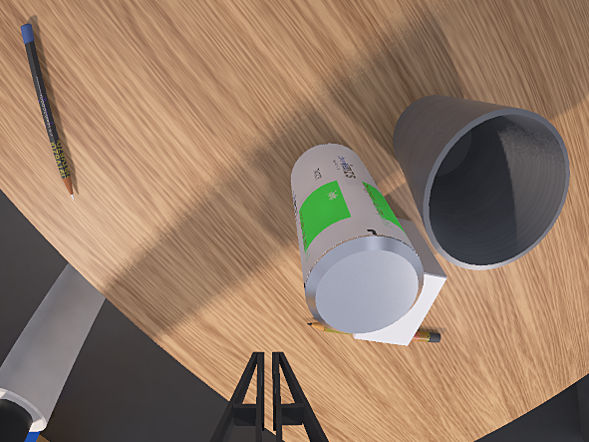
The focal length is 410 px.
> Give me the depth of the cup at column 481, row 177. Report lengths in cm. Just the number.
25.9
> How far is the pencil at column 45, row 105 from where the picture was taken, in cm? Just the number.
23.9
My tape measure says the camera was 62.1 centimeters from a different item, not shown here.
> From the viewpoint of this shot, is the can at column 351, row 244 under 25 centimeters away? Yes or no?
yes
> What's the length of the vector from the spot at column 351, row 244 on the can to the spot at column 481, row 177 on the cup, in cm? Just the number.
15.2
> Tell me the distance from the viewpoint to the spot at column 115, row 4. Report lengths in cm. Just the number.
22
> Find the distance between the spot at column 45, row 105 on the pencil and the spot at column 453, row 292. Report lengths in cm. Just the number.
36.6
